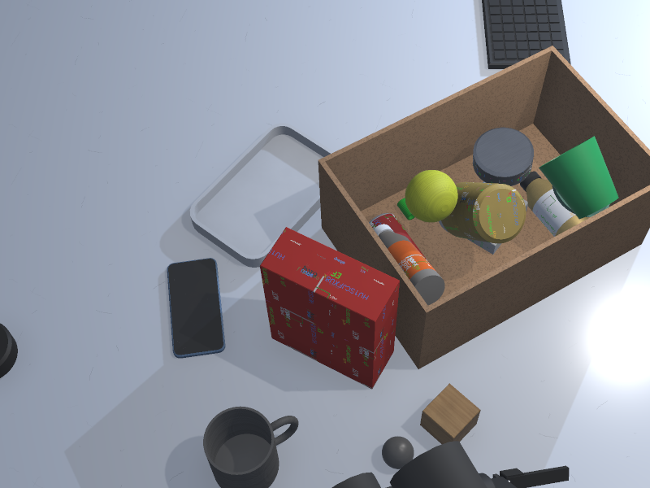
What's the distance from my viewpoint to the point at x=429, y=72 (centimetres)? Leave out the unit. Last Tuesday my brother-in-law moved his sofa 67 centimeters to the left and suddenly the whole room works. 159
